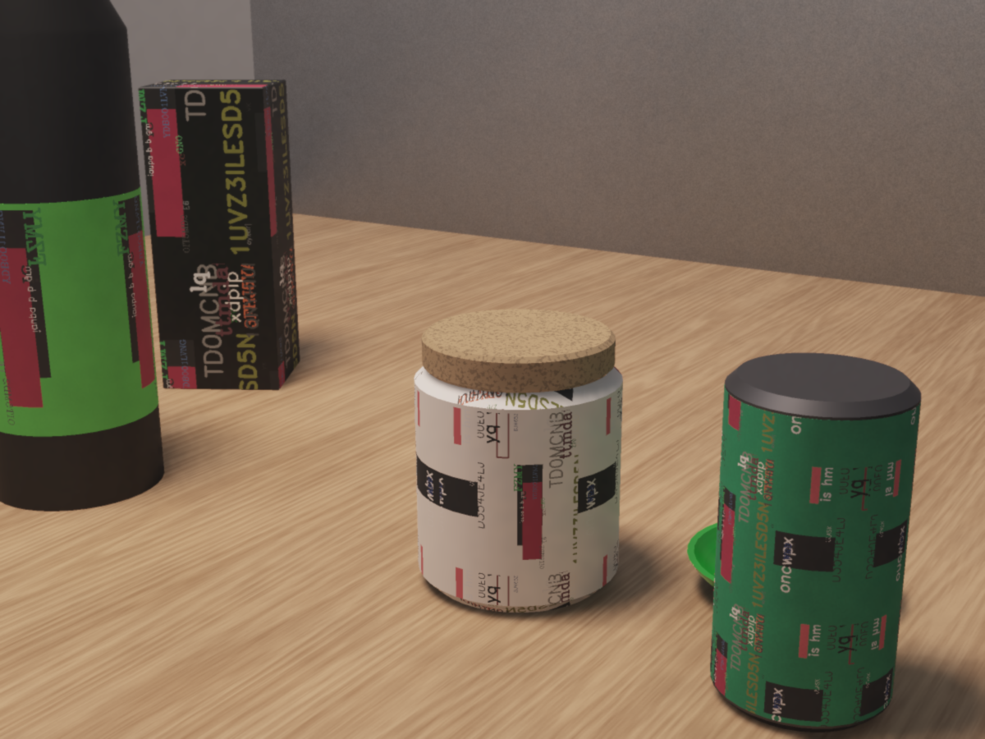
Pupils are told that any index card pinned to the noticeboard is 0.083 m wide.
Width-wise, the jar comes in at 0.086 m.
